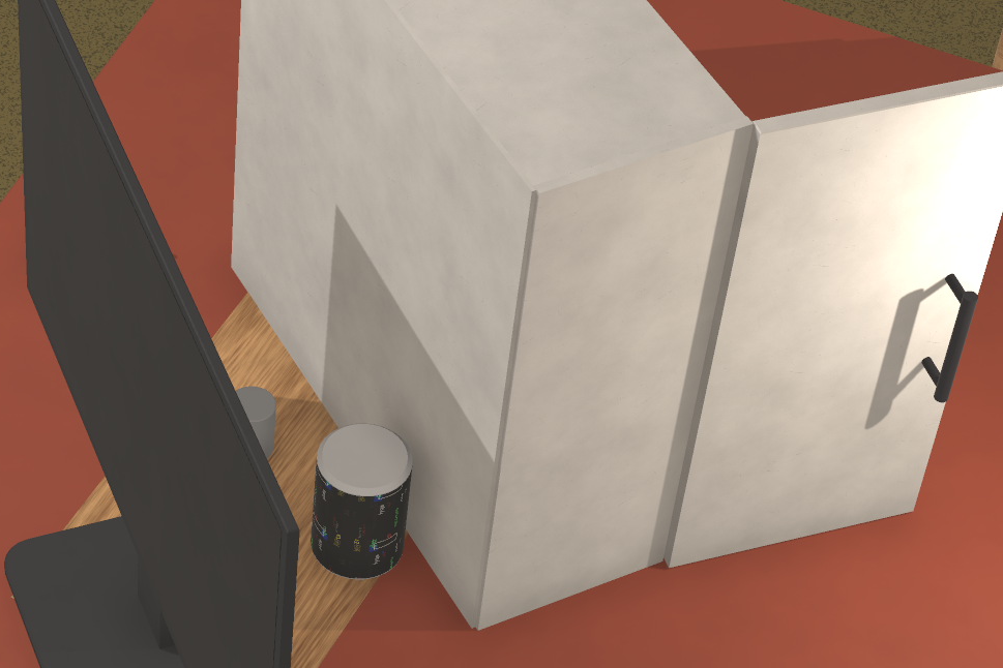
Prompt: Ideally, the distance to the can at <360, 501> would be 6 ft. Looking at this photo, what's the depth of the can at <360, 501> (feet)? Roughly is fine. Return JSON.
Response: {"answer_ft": 8}

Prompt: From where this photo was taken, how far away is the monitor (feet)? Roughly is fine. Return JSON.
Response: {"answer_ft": 7}

